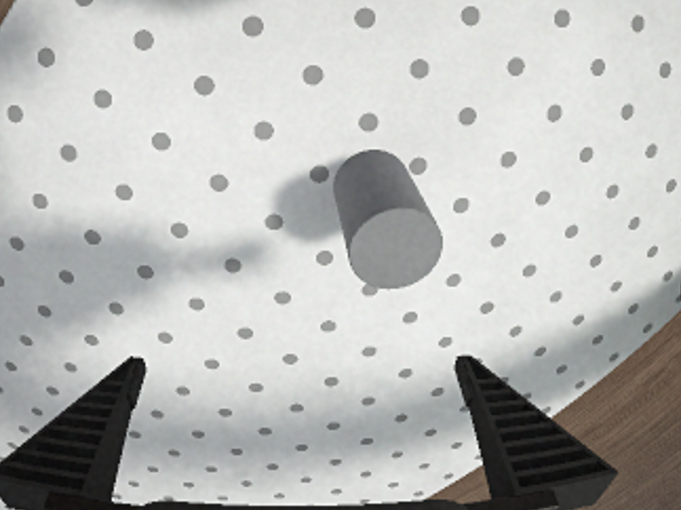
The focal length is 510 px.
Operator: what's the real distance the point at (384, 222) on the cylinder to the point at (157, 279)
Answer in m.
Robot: 0.154 m
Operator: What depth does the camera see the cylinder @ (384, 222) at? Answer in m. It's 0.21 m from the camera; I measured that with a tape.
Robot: 0.21 m
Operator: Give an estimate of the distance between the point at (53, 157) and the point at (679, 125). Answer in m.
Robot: 0.379 m
